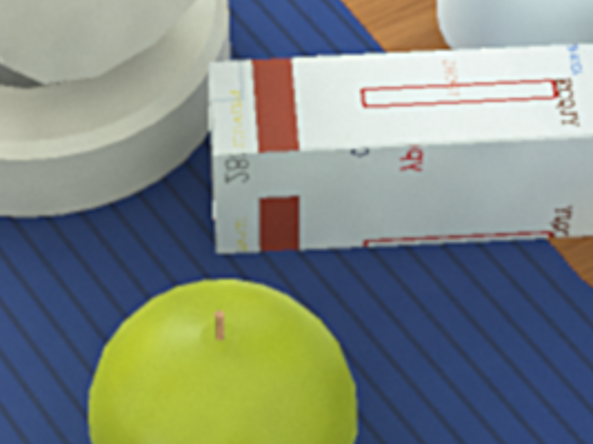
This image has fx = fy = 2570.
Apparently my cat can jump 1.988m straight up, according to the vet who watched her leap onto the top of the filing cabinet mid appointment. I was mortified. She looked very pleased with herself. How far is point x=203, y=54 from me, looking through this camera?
0.824m.
